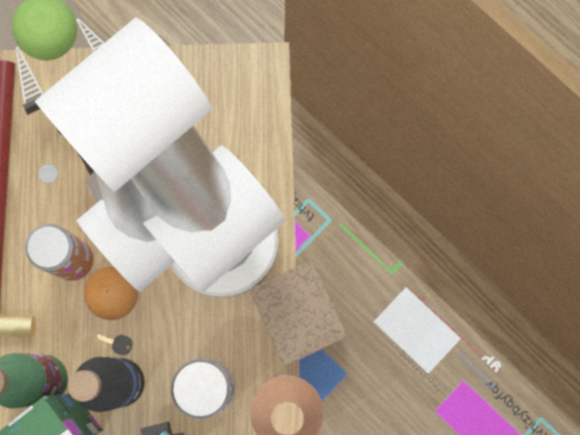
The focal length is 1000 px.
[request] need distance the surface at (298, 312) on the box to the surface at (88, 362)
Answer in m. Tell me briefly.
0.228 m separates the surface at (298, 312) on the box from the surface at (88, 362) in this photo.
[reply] It's 0.228 m, as stated.
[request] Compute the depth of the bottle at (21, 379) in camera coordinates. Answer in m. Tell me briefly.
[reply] Depth: 0.97 m.
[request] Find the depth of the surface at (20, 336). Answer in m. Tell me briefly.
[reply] The depth is 1.12 m.
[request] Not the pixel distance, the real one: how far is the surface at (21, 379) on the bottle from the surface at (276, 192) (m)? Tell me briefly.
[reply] I get 0.365 m.
